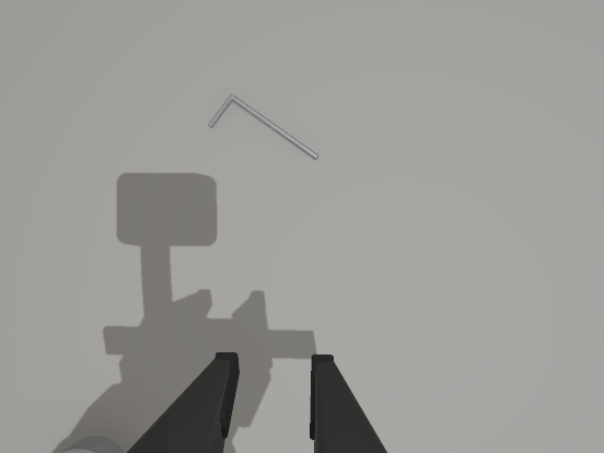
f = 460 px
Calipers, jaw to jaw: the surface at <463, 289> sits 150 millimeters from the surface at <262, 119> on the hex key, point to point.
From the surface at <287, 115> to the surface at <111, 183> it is 108 millimeters.
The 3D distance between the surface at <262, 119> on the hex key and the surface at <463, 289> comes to 150 millimeters.
